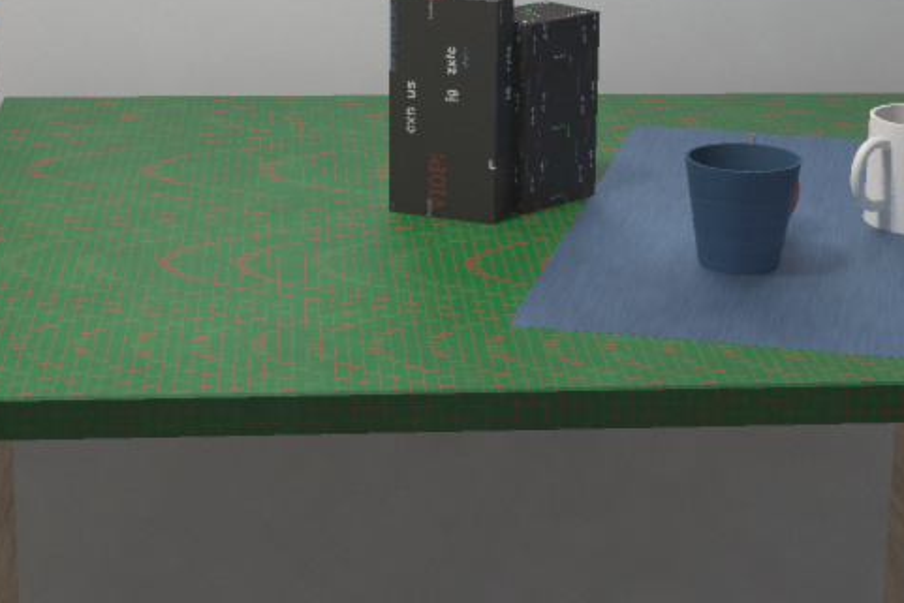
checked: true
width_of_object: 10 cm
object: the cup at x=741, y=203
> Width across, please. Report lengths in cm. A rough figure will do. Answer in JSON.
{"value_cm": 10}
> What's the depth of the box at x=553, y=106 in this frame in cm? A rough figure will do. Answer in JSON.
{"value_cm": 249}
